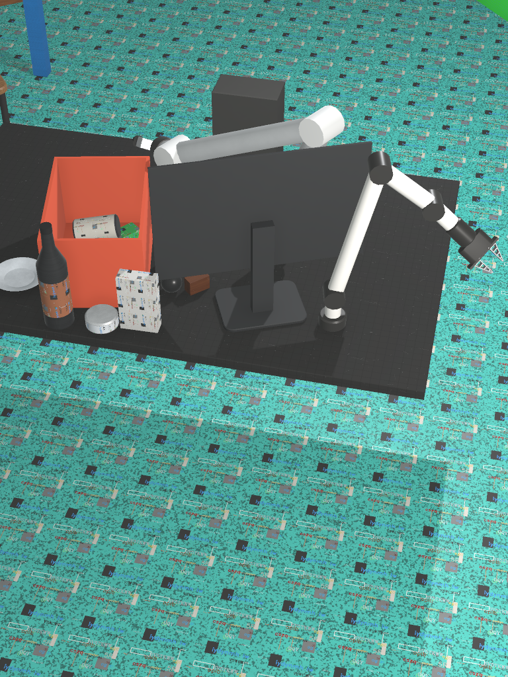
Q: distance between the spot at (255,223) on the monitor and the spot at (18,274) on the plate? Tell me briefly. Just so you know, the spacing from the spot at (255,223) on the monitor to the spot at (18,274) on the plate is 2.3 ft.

It's 2.3 ft.

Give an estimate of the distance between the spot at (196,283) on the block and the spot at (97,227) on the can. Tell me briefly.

Straight line: 1.1 ft.

